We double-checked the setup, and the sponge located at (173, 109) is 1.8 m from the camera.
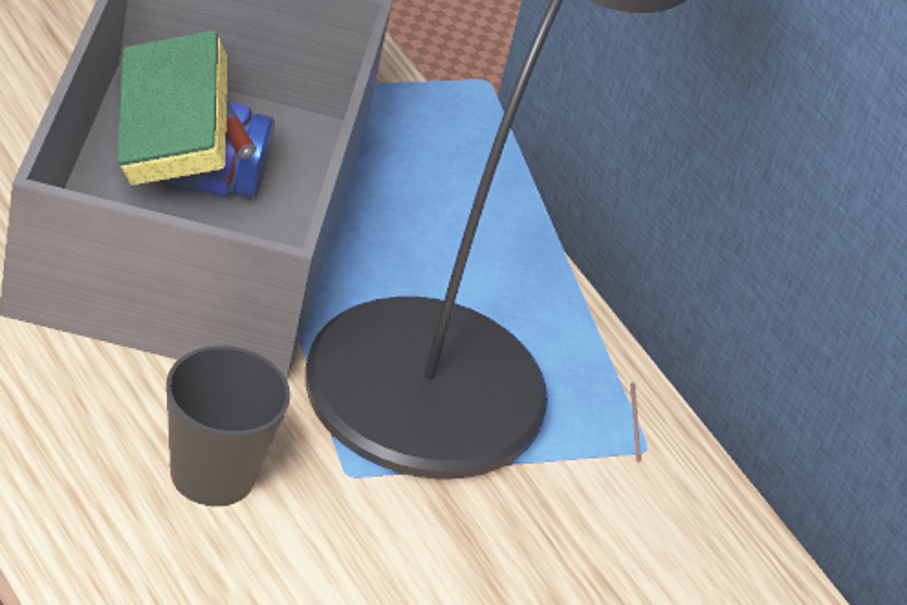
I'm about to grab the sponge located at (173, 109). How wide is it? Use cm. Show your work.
Depth = 180.0 cm (your figure)
Edges: (120, 108), (226, 108)
Size in the image = 226 - 120 = 106 px
Focal length ≈ 2720 px
True size = depth · size in the image / focal length = 180.0 · 106 / 2720 = 7.0 cm
